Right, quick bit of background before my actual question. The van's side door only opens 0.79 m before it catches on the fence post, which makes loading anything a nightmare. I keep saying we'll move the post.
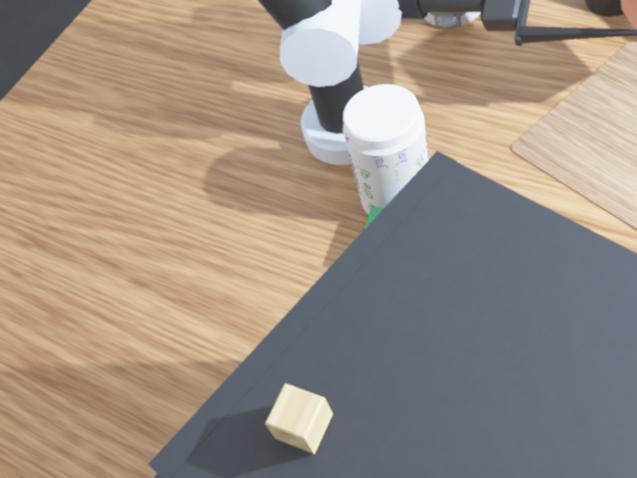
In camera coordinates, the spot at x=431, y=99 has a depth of 0.984 m.
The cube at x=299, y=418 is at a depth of 0.415 m.
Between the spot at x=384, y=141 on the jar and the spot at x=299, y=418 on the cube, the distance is 0.411 m.
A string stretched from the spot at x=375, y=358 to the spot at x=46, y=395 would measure 0.534 m.
